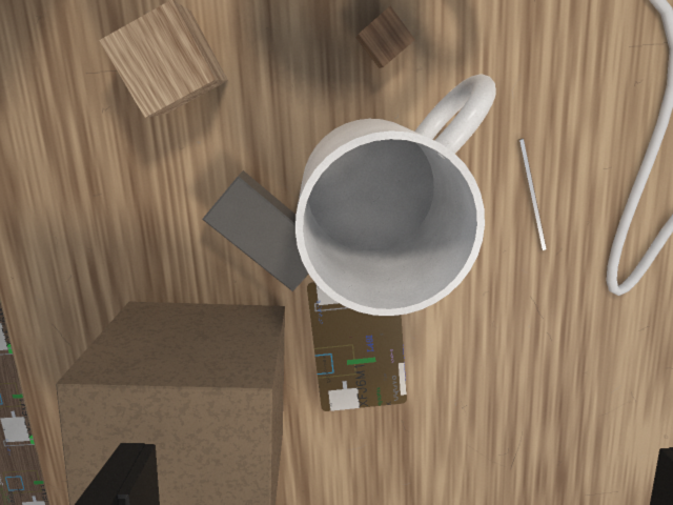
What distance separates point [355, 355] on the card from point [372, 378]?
0.019 m.
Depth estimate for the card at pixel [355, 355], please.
0.335 m.
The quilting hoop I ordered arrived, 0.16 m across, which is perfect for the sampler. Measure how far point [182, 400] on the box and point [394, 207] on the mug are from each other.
0.15 m.
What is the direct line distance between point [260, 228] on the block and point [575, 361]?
0.212 m.
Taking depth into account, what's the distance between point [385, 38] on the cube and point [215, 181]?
0.117 m.
